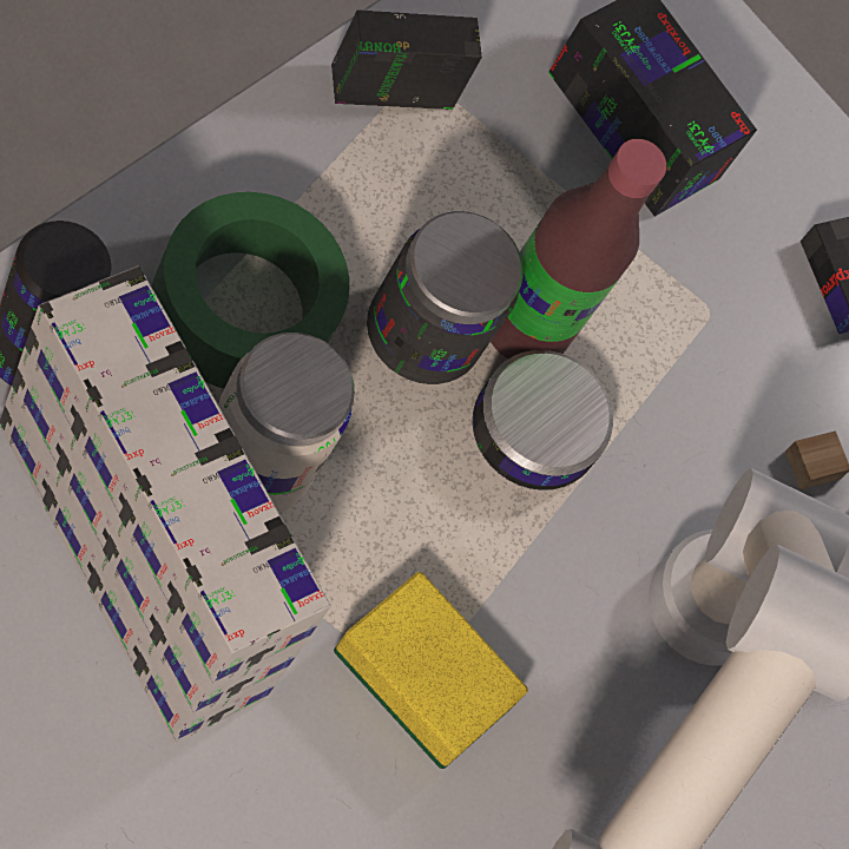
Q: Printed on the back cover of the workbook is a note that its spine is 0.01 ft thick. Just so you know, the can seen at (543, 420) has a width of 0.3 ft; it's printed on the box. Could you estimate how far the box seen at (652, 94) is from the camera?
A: About 6.7 ft
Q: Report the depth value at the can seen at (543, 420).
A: About 6.4 ft
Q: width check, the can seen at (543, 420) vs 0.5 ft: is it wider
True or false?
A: False
